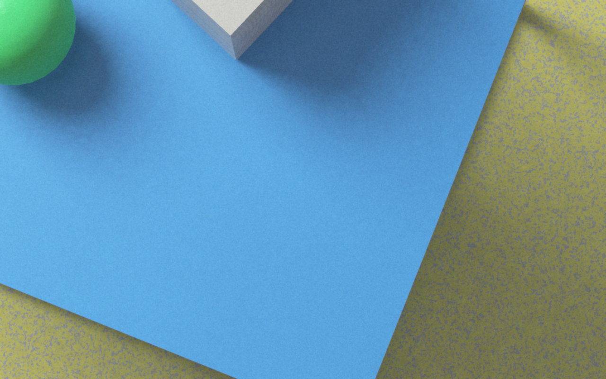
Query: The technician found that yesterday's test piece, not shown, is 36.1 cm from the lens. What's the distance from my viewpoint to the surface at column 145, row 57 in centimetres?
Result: 119.3
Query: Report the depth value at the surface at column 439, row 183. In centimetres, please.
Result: 118.5
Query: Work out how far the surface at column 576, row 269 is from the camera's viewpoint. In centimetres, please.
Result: 149.2
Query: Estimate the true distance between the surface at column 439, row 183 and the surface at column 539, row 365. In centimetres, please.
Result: 33.5
